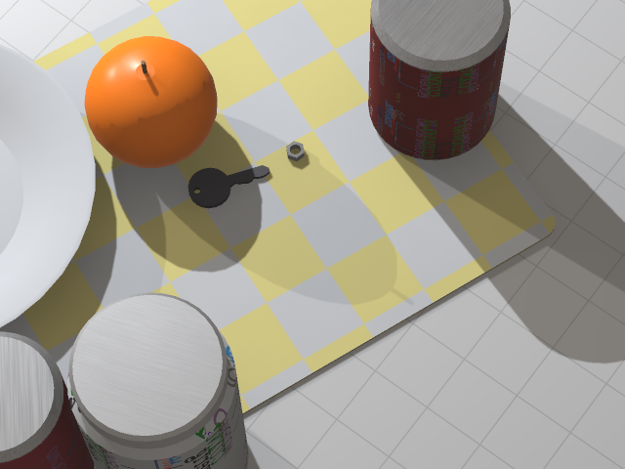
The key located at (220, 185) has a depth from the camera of 101.9 cm.
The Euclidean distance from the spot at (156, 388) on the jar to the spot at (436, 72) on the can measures 23.6 cm.
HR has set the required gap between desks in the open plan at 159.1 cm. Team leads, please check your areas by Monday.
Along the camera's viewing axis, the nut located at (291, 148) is 102.9 cm out.
